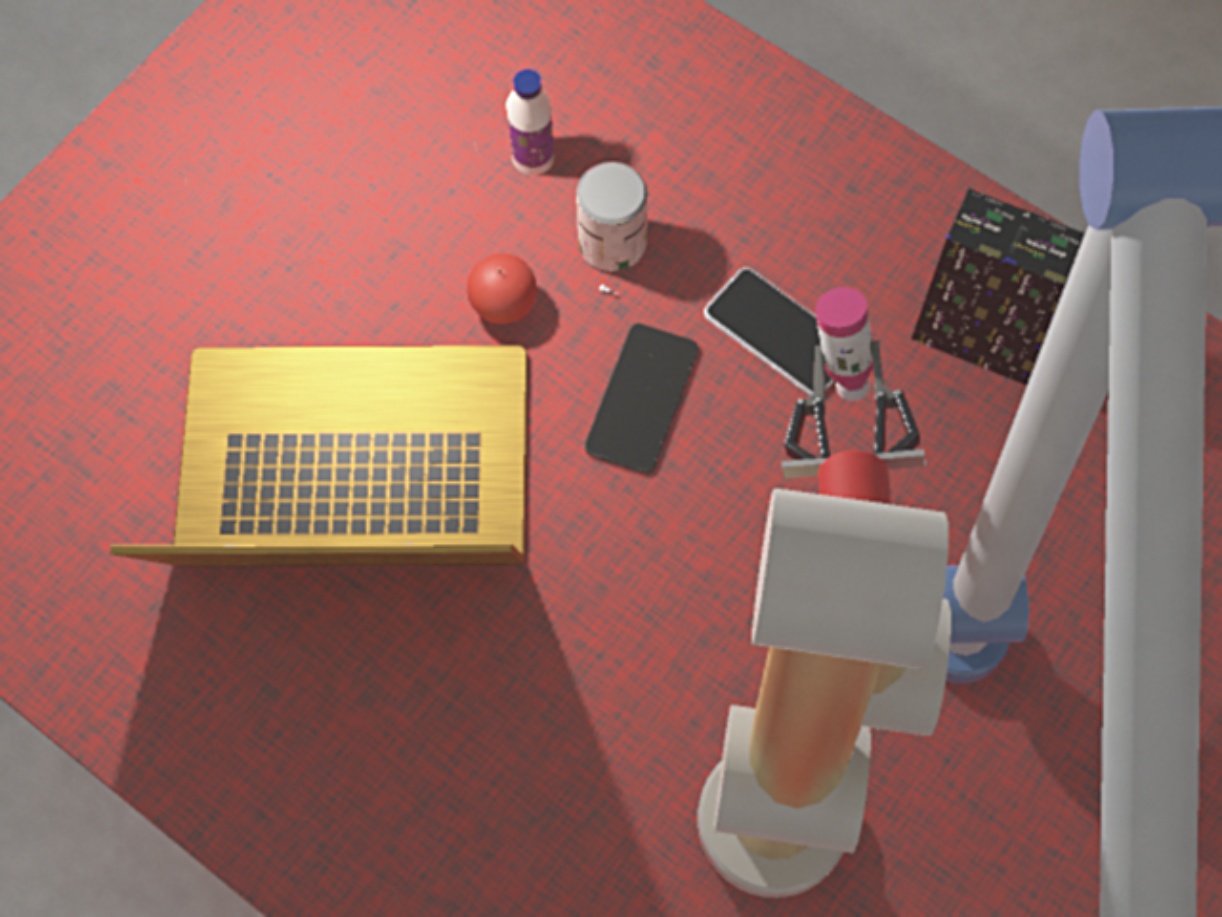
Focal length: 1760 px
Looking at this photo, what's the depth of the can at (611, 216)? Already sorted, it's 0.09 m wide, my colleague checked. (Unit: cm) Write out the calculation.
Actual size = 9.0 cm, as given
Endpoints: (579, 216), (646, 216)
Size in the image = 646 - 579 = 67 px
Distance = focal length × actual size / size in the image = 1760 × 9.0 / 67 = 236.4 cm
